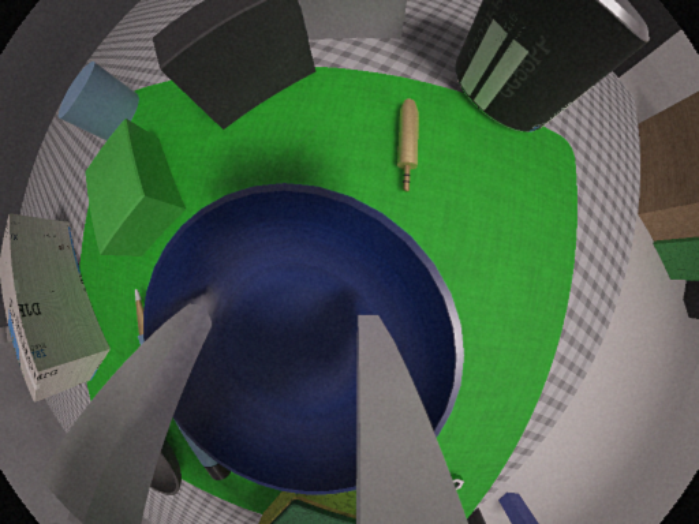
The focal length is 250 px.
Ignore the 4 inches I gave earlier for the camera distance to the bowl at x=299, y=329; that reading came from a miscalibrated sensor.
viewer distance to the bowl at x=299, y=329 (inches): 5
